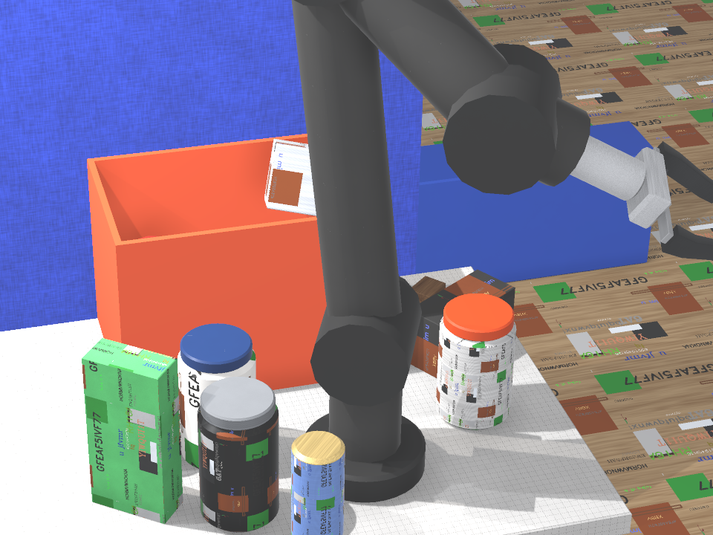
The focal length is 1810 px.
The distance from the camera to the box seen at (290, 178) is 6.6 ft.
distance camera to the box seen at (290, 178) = 6.6 ft
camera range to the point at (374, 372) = 6 ft
